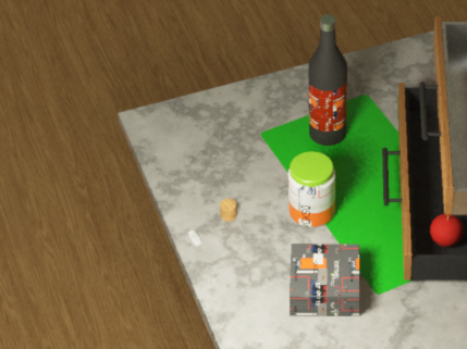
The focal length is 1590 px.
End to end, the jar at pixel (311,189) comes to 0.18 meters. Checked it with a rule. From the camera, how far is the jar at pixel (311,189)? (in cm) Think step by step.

Real size ≈ 18.0 cm, as given
Opposite edges: (311, 152), (311, 226)
Size in the image = 226 - 152 = 74 px
Depth = focal length * real size / size in the image = 1590 * 18.0 / 74 = 386.8 cm
